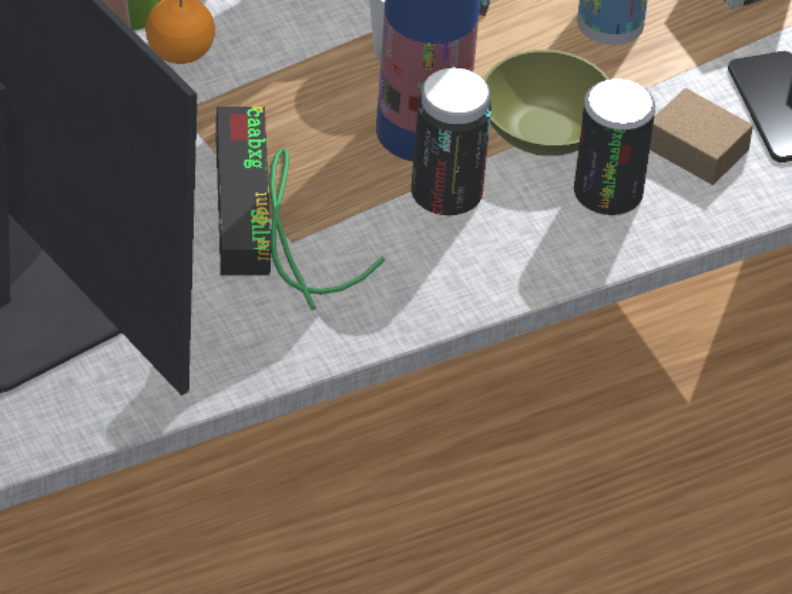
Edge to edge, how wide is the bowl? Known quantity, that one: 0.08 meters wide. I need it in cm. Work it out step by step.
Real span ≈ 8.0 cm (from the question)
Answer: 8.0 cm
